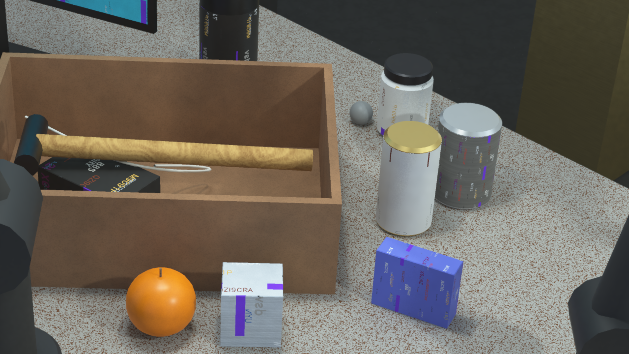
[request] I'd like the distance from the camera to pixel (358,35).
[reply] approximately 336 centimeters
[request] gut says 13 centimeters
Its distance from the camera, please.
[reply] approximately 336 centimeters
